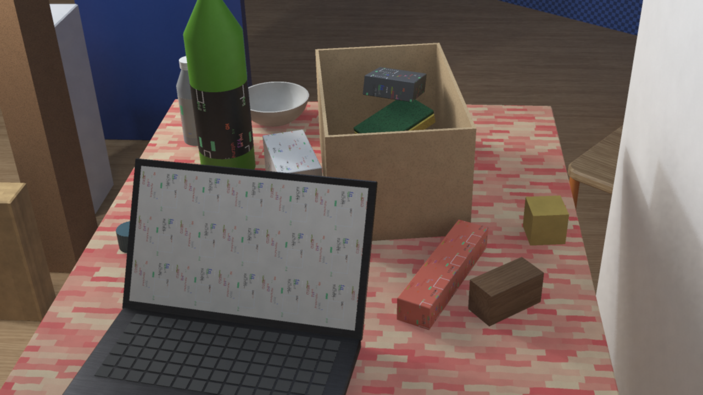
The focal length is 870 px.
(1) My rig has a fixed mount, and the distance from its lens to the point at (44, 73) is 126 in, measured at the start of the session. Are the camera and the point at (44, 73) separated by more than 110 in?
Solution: Yes.
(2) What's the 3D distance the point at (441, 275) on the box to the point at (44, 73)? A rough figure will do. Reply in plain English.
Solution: A string stretched from the point at (441, 275) on the box to the point at (44, 73) would measure 89 in.
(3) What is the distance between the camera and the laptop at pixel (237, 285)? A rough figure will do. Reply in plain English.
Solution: The z-distance from the camera to the laptop at pixel (237, 285) is 54 in.
